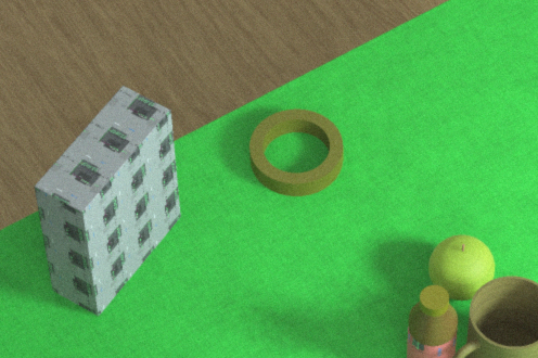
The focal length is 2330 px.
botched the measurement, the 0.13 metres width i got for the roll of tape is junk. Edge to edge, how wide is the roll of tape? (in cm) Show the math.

Distance ≈ 262.7 cm
Opposite edges: (250, 152), (342, 152)
Size in pixels = 342 - 250 = 92 px
True size = distance × size in pixels / focal length = 262.7 × 92 / 2330 = 10.4 cm
